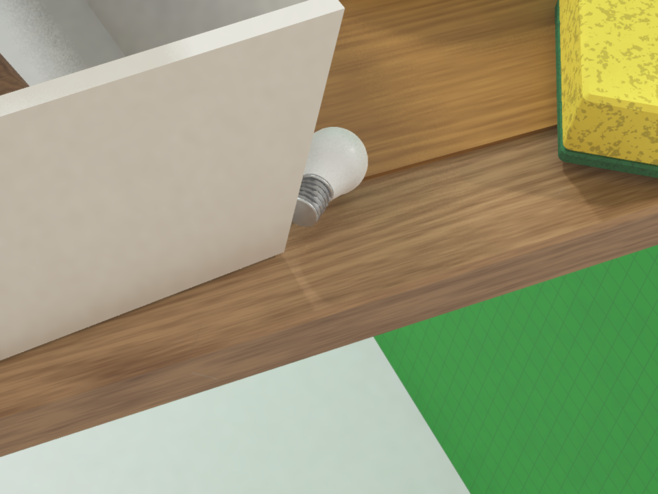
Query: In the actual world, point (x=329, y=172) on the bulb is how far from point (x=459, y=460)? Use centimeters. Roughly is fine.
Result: 93
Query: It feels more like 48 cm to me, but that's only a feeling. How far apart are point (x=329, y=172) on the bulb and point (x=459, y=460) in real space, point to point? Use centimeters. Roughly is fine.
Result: 93
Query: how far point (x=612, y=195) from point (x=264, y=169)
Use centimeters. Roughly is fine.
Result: 16
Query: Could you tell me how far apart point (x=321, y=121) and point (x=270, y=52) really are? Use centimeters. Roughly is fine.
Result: 14
